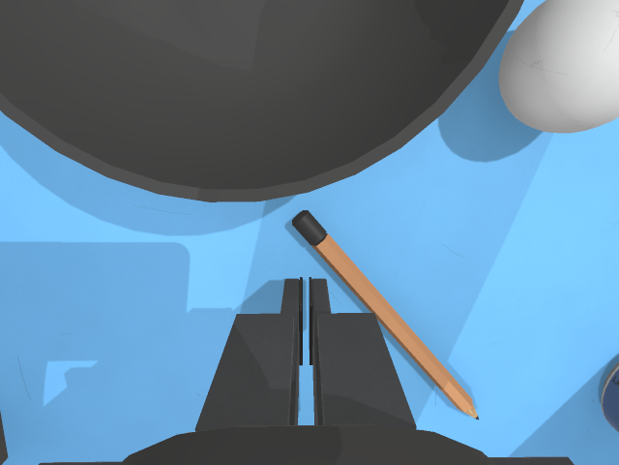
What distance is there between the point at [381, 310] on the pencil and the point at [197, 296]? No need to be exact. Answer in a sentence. A string stretched from the point at [381, 310] on the pencil to the point at [197, 296] would measure 8 cm.
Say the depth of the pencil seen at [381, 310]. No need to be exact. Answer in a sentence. Seen from the camera, the pencil seen at [381, 310] lies at a depth of 14 cm.
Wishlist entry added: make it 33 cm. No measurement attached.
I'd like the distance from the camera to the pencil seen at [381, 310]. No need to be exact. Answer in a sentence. The pencil seen at [381, 310] has a depth from the camera of 14 cm.
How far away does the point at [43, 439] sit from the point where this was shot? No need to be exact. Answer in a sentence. The z-distance from the camera to the point at [43, 439] is 16 cm.
